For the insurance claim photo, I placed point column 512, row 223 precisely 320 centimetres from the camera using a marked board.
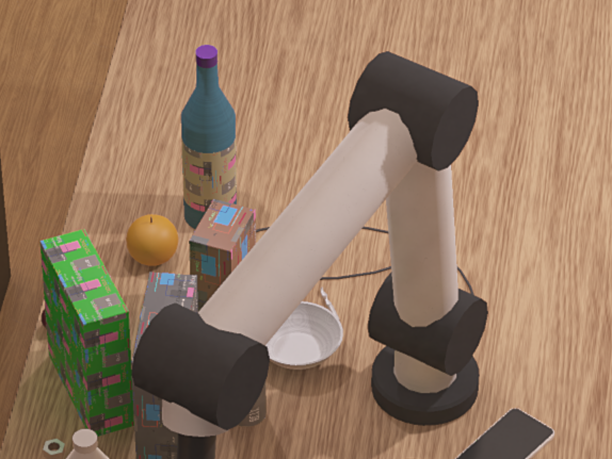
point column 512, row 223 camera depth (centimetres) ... 320
